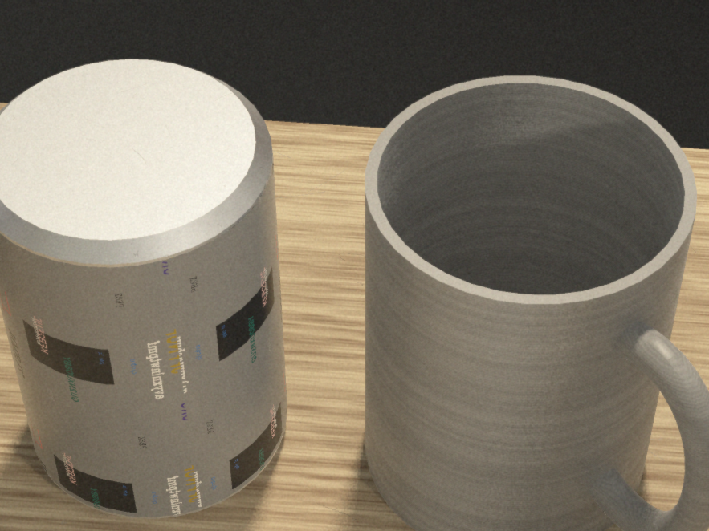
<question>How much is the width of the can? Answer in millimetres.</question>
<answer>It's about 71 millimeters across.</answer>
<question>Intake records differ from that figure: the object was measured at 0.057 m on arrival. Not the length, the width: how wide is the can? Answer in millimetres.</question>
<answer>You said it's 57 millimeters.</answer>
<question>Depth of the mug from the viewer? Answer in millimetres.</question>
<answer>The depth is 319 millimeters.</answer>
